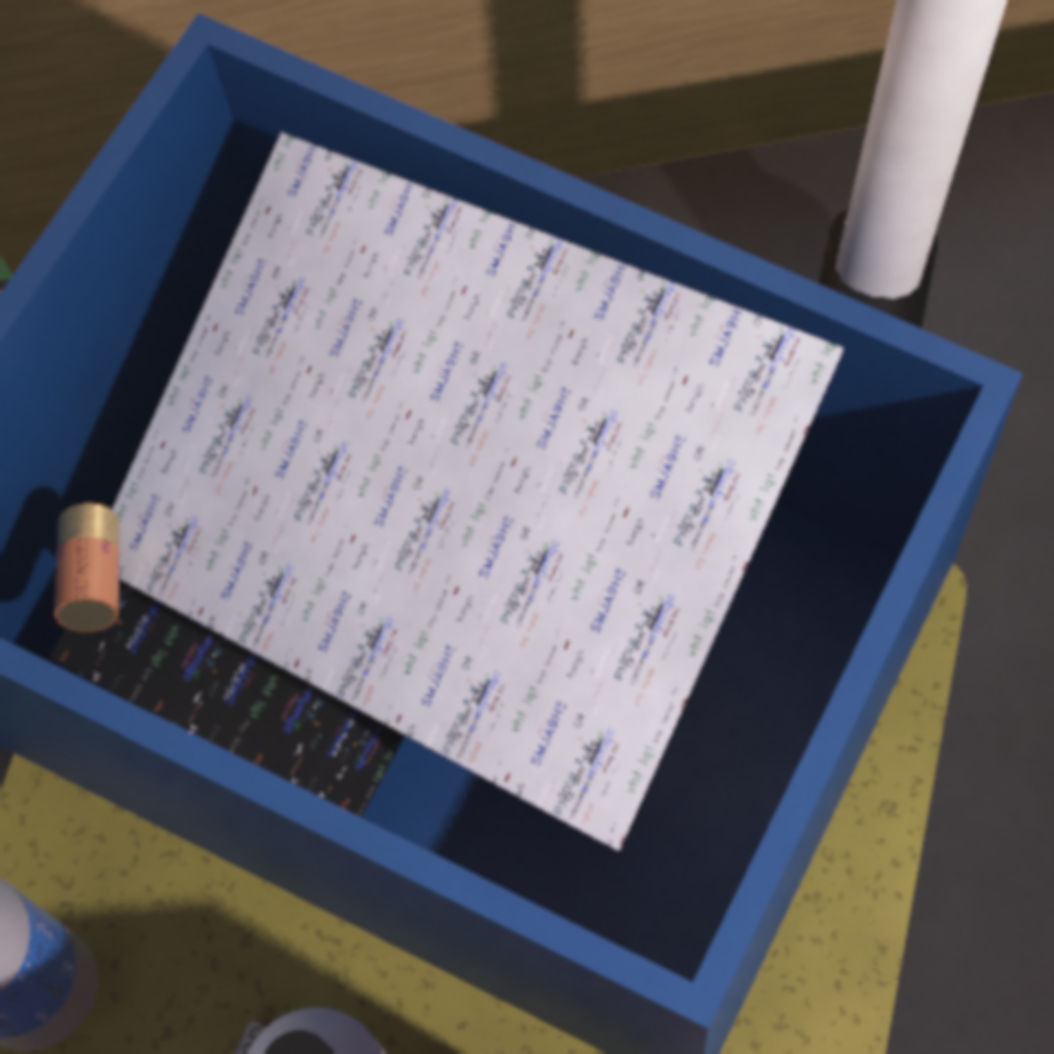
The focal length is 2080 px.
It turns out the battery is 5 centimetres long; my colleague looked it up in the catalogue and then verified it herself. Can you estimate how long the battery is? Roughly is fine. It's 5 centimetres, as stated.
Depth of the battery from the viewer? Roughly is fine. 81 centimetres.
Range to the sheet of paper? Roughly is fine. 78 centimetres from the camera.
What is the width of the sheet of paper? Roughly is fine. 19 centimetres
